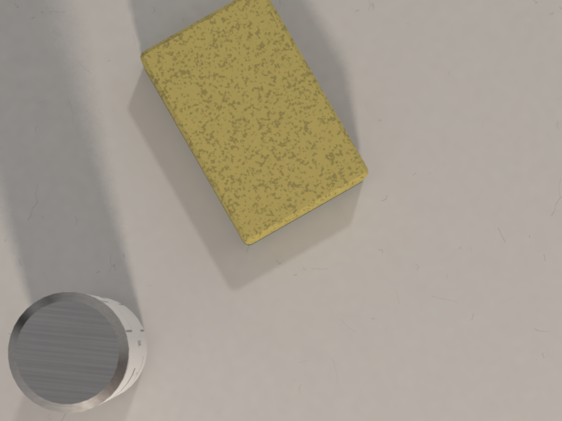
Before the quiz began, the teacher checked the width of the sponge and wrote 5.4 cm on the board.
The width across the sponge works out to 5.4 cm.
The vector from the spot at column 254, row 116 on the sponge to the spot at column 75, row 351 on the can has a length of 13 cm.
